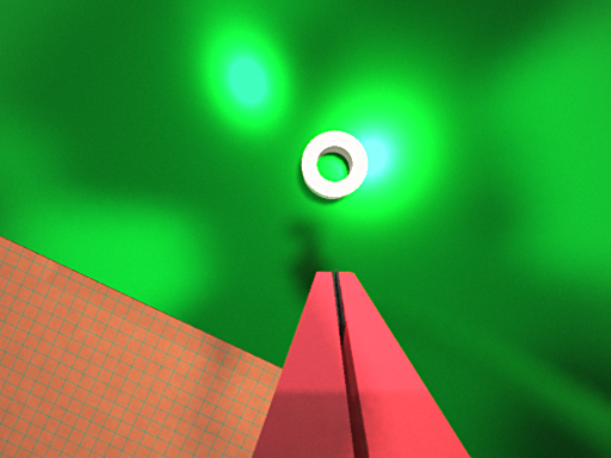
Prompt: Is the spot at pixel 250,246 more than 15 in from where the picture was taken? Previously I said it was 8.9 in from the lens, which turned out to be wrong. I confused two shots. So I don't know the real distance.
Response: nope

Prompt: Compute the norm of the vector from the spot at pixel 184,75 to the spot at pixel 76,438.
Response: 63.1 in

